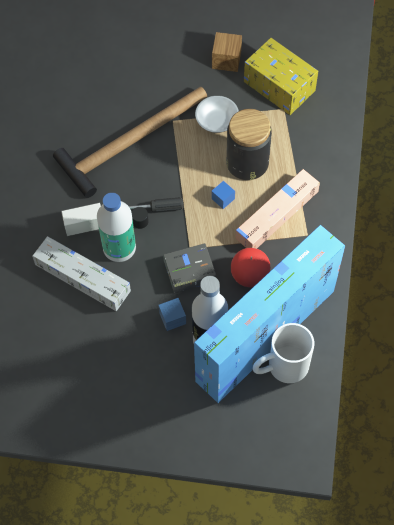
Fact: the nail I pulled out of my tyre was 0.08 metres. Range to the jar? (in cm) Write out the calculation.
Real span ~ 7.9 cm
Endpoints: (227, 144), (270, 145)
Span in pixels = sqrt((270 - 227)**2 + (145 - 144)**2) = 43 px
Focal length ~ 1090 px
Distance = focal length * real span / span in pixels = 1090 * 7.9 / 43 = 200.3 cm
